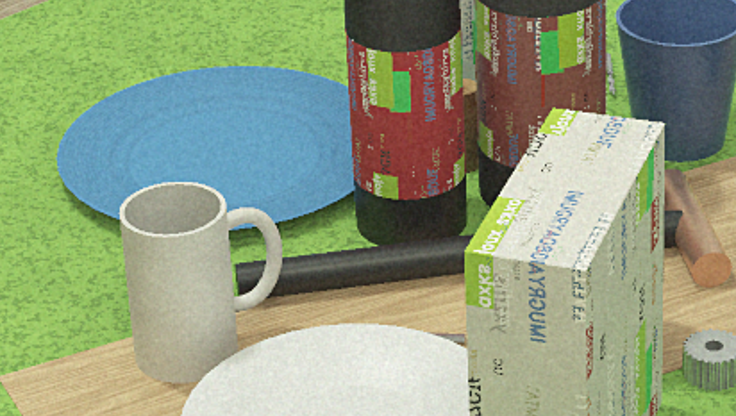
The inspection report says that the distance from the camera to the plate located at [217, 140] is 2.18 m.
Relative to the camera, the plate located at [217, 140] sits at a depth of 2.18 m.
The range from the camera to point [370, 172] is 2 m.
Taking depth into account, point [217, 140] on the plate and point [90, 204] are 0.15 m apart.
